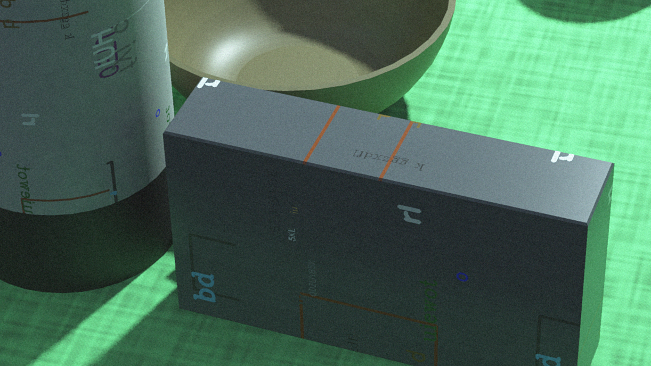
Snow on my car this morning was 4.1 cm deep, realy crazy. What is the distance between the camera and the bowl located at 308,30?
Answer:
91.5 cm
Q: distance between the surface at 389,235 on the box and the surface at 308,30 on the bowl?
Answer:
21.8 cm
